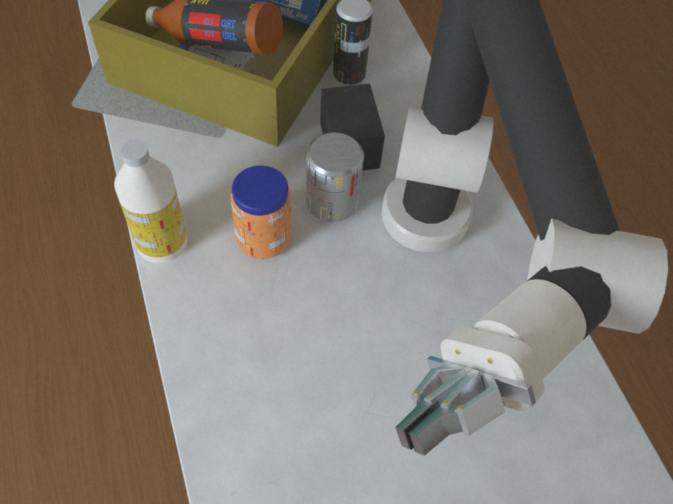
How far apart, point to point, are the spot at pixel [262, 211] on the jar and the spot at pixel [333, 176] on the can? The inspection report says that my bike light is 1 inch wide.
Approximately 4.2 inches

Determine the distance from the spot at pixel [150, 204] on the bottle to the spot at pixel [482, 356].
Approximately 17.6 inches

